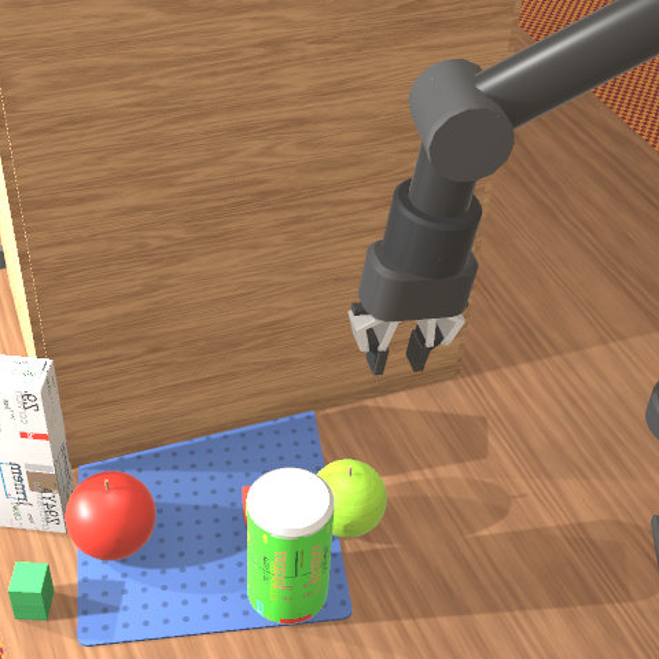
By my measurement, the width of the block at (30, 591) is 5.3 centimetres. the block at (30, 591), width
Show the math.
True size = 5.3 cm (as stated)
So the width is 5.3 cm.
